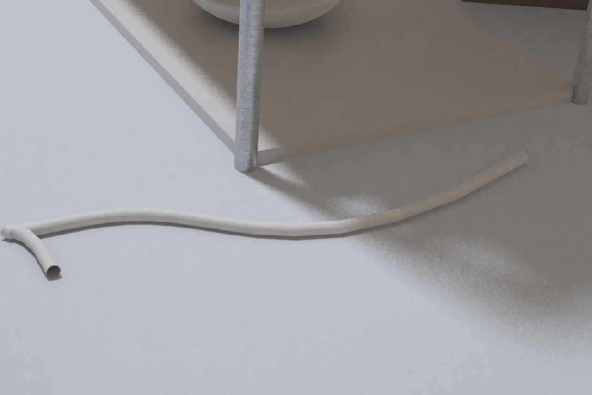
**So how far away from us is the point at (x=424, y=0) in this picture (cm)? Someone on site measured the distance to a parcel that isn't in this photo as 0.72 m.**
76.6

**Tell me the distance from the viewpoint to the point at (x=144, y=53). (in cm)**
66.6

